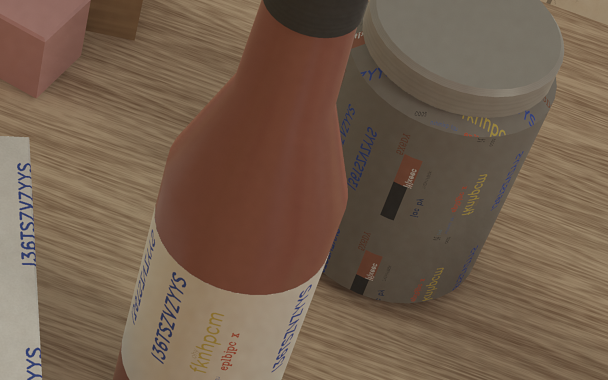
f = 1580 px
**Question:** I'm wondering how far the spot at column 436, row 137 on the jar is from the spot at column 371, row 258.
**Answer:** Approximately 7.5 centimeters.

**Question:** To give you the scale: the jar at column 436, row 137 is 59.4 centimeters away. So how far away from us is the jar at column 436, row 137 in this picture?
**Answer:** From what you told me, 59.4 centimeters.

